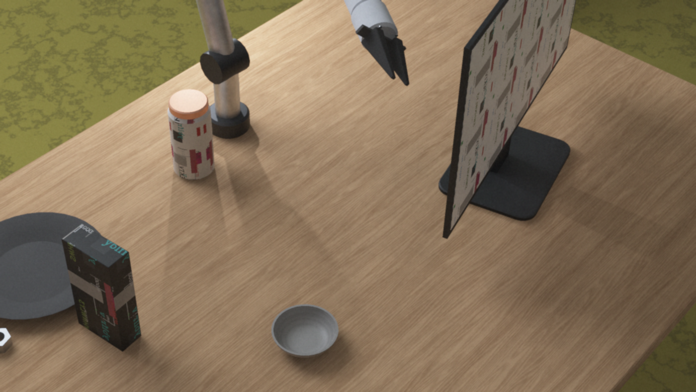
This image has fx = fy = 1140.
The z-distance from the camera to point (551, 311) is 1.7 meters.
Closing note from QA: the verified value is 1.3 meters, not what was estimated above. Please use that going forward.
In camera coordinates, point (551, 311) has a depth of 1.3 meters.
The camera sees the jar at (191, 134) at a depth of 1.4 meters.
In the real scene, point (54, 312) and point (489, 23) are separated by 0.6 meters, point to point.
